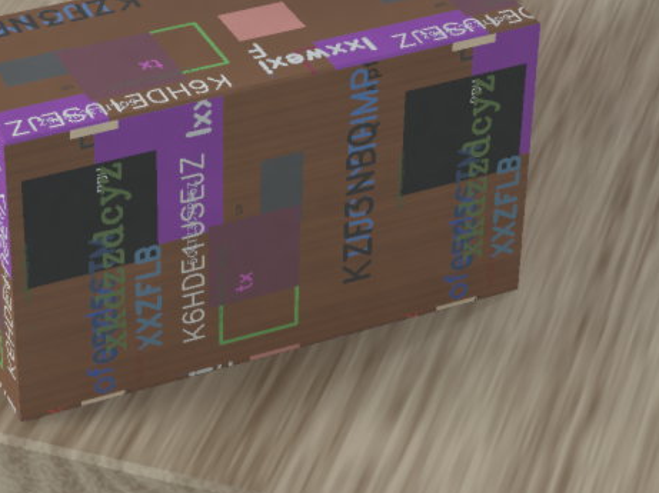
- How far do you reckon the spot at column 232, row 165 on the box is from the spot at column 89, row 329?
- The distance is about 2.4 in.
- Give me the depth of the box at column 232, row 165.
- Around 25.2 in.
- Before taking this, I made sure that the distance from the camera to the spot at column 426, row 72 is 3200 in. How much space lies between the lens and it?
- Roughly 25.7 in. The 3200 in figure must have the wrong number or unit.
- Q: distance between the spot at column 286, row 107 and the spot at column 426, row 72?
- The distance is about 1.7 in.
